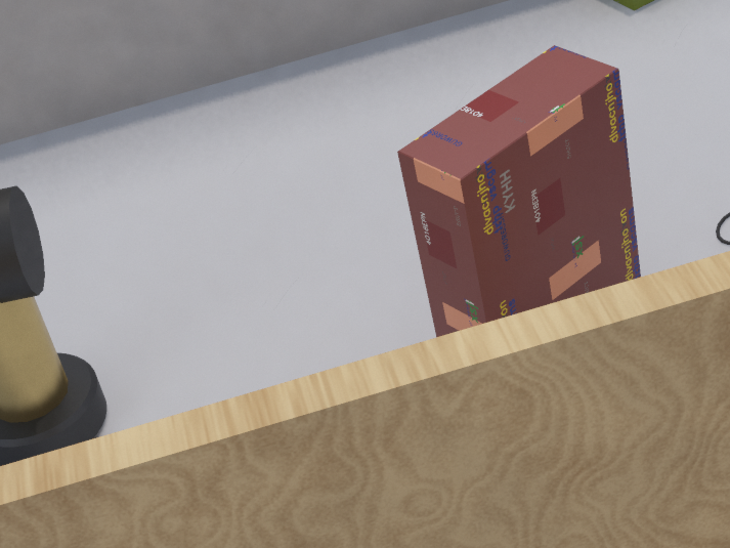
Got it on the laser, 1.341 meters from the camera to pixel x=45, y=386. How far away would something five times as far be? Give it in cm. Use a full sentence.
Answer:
That comes to 670.5 centimeters.
